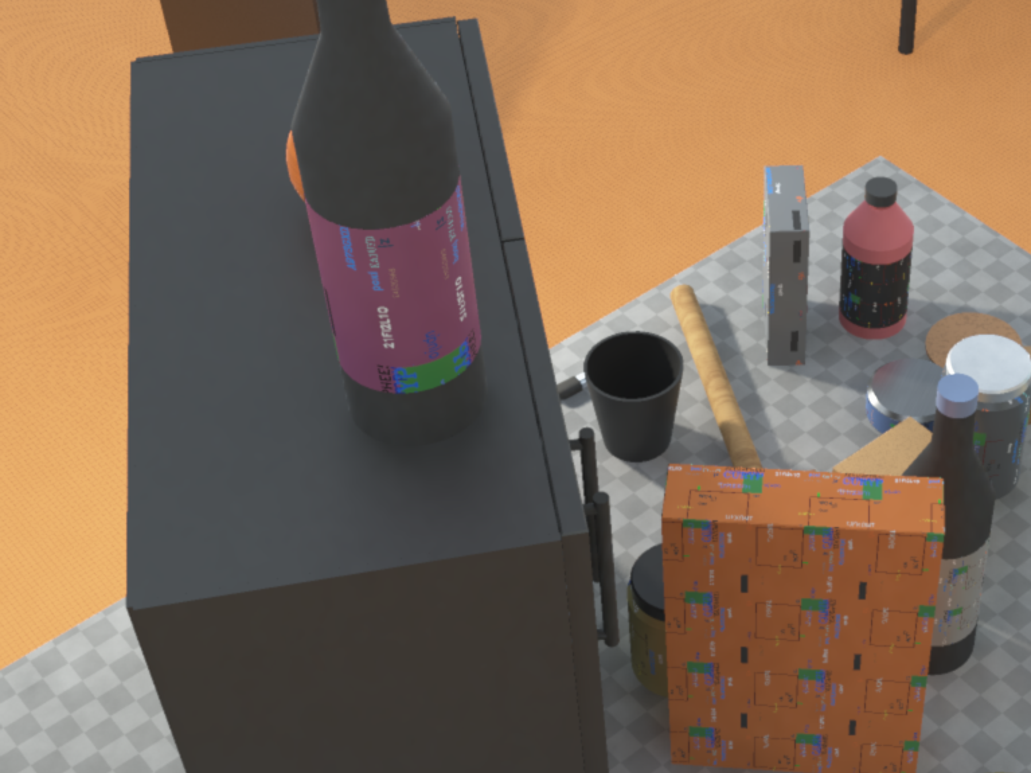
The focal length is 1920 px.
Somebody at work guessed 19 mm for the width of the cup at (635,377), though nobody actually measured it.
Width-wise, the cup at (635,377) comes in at 78 mm.
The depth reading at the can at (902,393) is 1777 mm.
